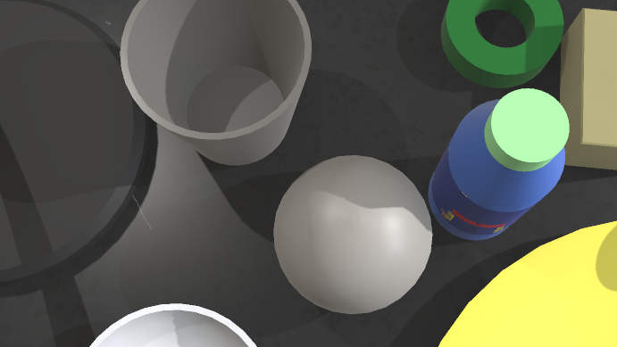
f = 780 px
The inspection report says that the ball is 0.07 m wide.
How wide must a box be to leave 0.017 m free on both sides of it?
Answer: Going by the figure you gave, it's 0.104 m.
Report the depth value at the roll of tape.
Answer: 0.422 m from the camera.
